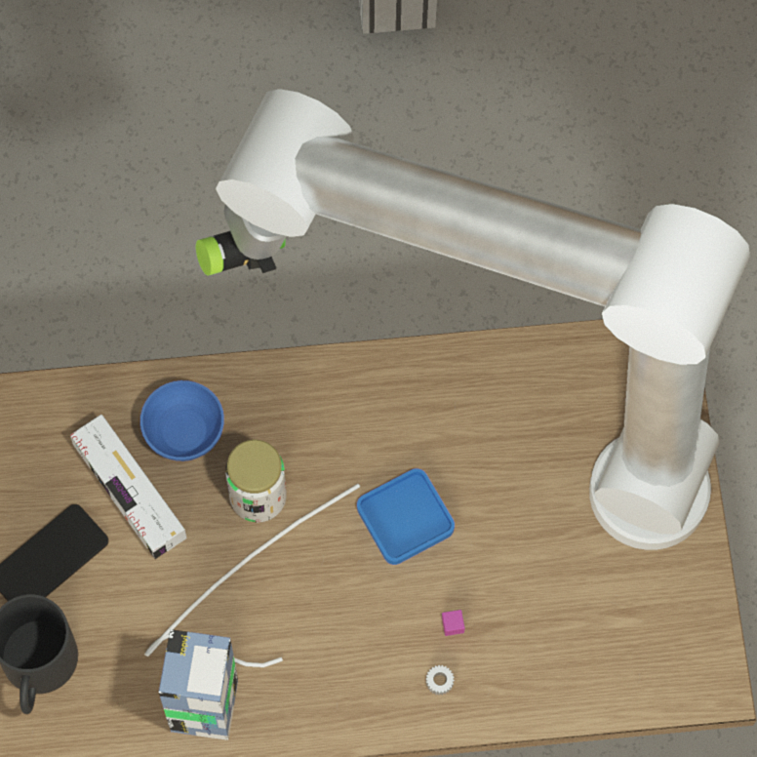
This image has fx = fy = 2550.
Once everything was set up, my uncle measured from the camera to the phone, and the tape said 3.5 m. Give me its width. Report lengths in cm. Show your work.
Depth = 350.0 cm (given)
Edges: (31, 537), (65, 578)
Span in pixels = √((65 − 31)² + (578 − 537)²) = 53 px
Real span = depth × span in pixels ÷ focal length = 350.0 × 53 ÷ 2550 = 7.3 cm
